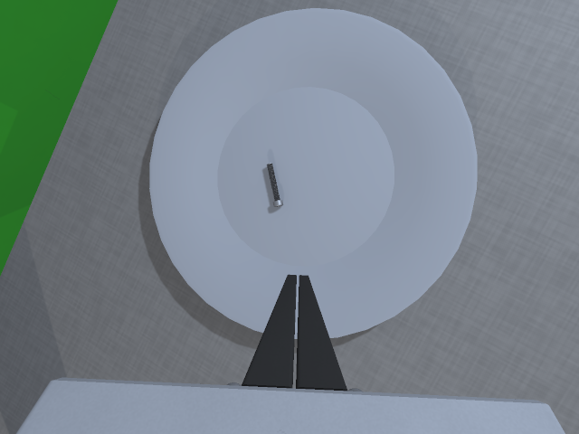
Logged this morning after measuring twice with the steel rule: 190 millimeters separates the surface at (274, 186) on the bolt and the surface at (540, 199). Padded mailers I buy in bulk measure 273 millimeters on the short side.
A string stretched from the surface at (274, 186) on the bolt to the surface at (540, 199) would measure 190 millimeters.
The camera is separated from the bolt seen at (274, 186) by 272 millimeters.
